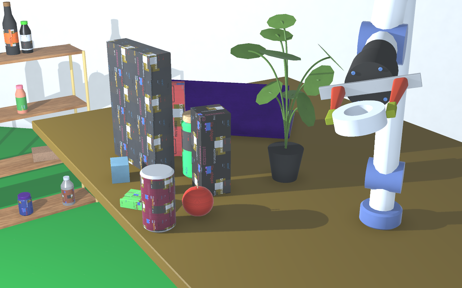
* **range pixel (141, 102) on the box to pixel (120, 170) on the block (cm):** 16.2
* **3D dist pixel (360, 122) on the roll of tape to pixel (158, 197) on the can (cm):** 58.1
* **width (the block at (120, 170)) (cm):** 4
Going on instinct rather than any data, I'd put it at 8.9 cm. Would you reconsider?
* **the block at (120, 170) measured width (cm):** 4
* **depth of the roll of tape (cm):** 63.3
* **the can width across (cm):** 6.4
